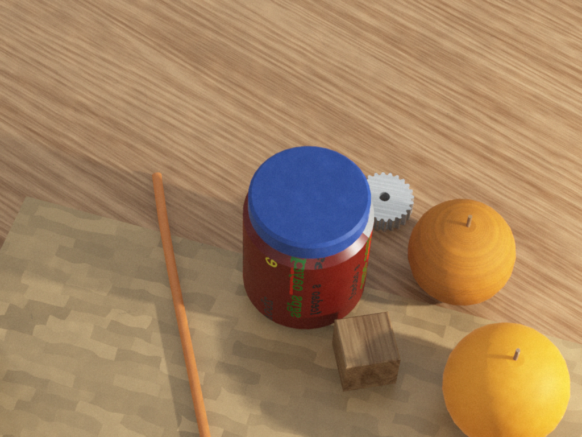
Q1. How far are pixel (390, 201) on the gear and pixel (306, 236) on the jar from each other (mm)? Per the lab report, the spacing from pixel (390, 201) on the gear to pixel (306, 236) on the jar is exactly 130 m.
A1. I think there's been a mix-up: it looks like 131 mm, not 130 m.

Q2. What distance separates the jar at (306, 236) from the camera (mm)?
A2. 804 mm or so.

